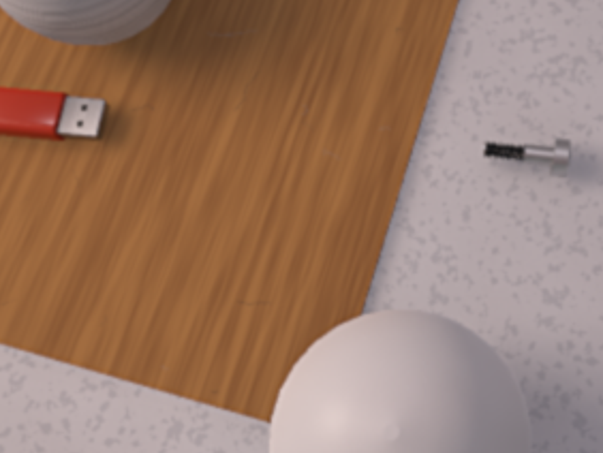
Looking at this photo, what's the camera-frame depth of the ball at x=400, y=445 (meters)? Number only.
0.165
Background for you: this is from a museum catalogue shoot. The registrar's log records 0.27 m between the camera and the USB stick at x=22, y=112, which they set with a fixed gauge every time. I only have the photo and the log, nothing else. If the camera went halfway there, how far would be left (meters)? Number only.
0.135
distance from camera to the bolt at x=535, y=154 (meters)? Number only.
0.24
